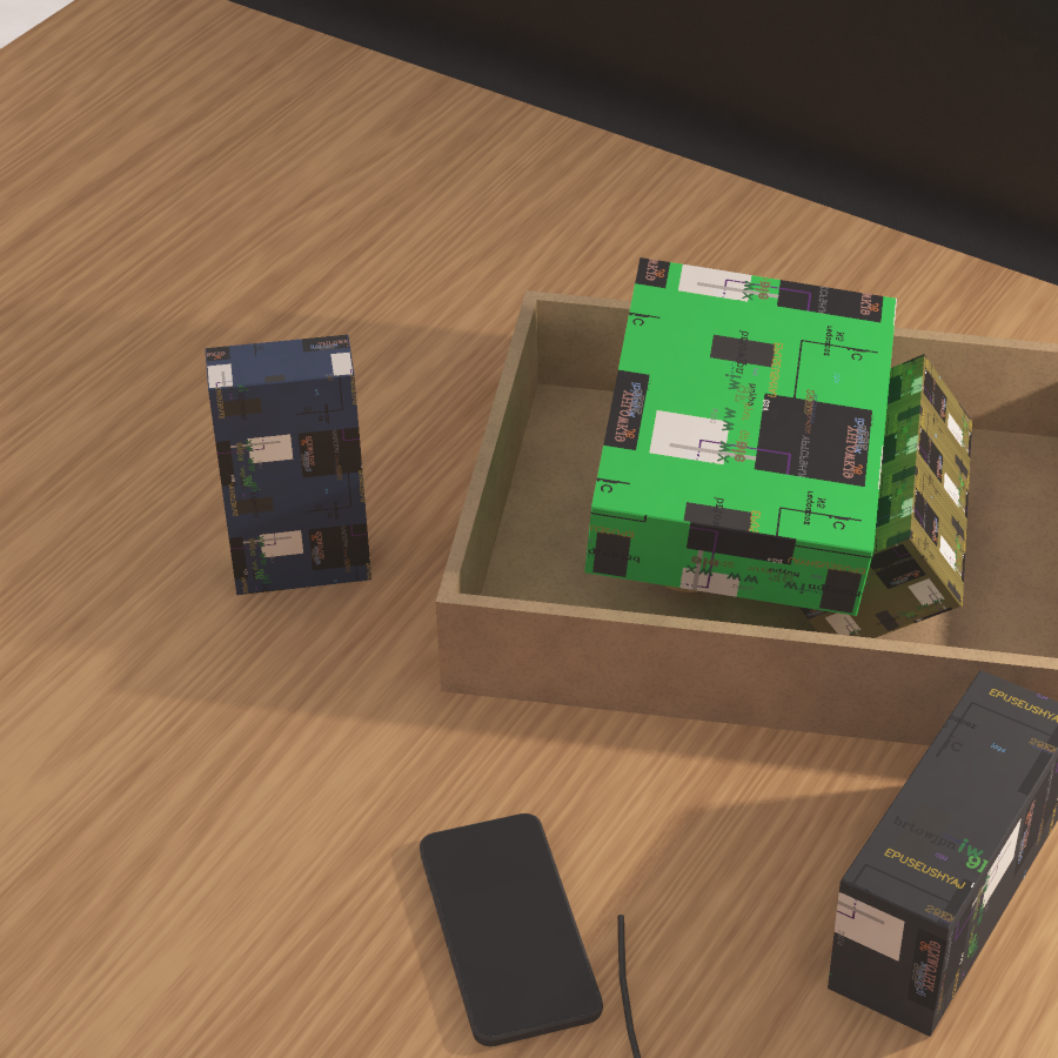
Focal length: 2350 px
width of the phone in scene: 7 cm
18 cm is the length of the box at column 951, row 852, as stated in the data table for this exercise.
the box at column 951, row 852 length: 18 cm
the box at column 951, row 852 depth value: 111 cm
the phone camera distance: 117 cm
